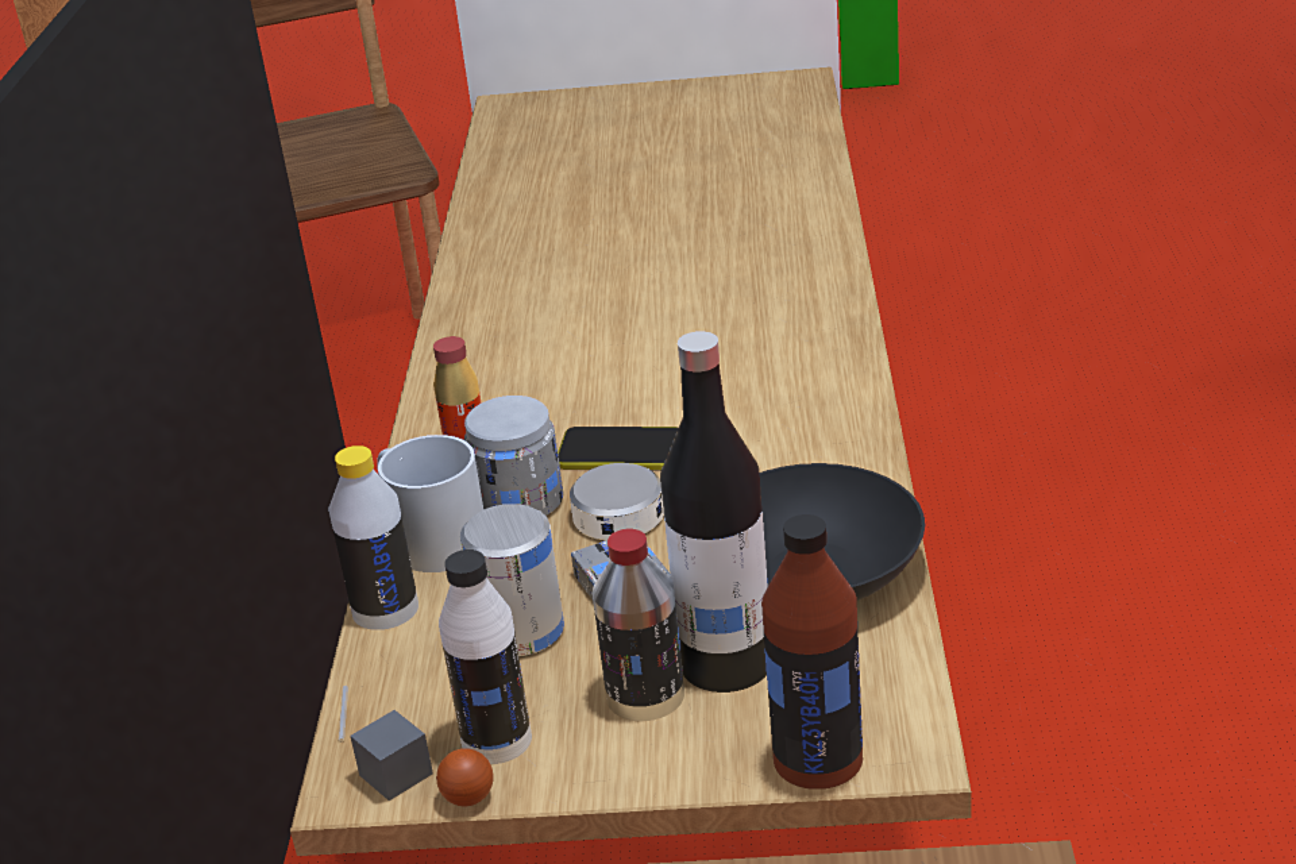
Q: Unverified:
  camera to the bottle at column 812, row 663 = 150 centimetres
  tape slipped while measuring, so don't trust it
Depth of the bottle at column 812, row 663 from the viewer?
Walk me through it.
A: Physical span ≈ 6.6 cm
Edges: (766, 654), (858, 649)
Span in pixels = √((858 − 766)² + (654 − 649)²) = 92 px
Focal length ≈ 1830 px
Distance from the camera = focal length × physical span ÷ span in pixels = 1830 × 6.6 ÷ 92 = 131.3 cm
